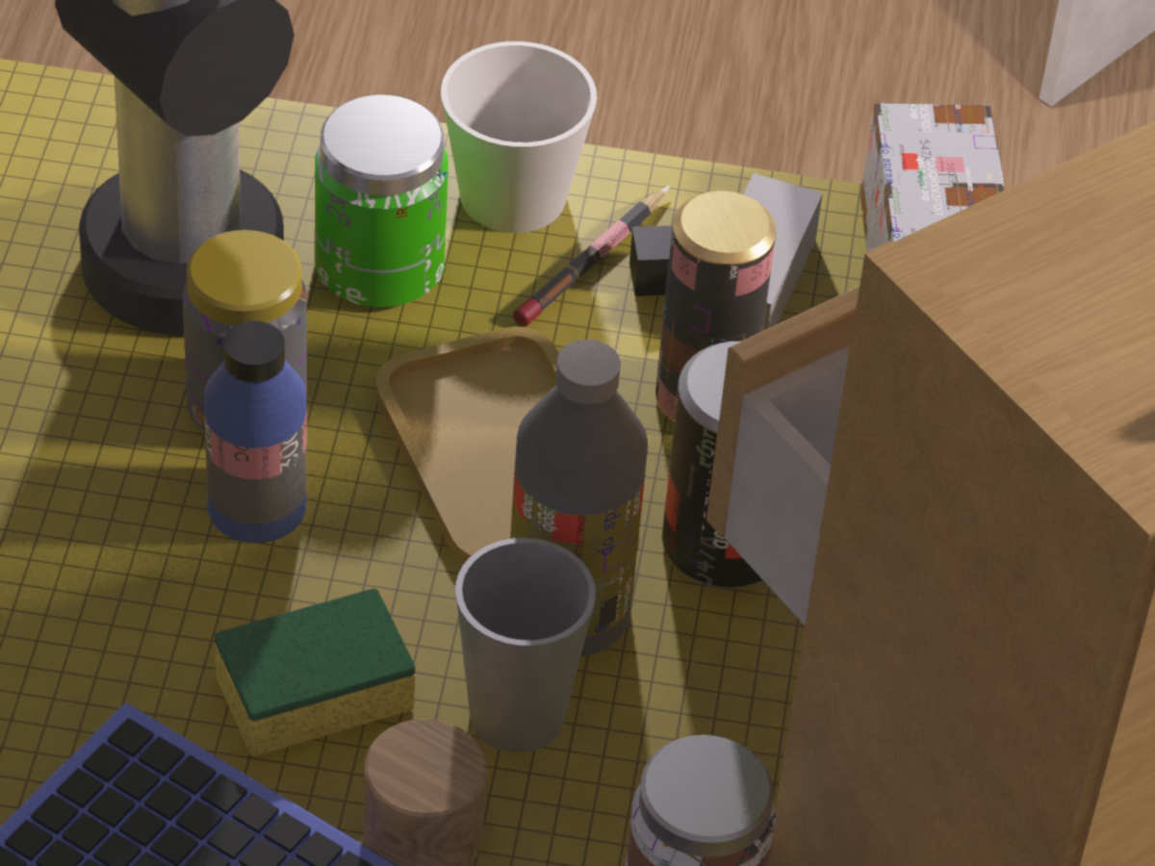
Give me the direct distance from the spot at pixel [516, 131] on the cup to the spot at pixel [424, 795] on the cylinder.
1.6 feet

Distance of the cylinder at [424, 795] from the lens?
5.5 feet

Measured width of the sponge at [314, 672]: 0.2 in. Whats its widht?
It looks closer to 0.2 feet, so I'd double-check that 0.2 in.

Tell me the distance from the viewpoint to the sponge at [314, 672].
5.7 feet

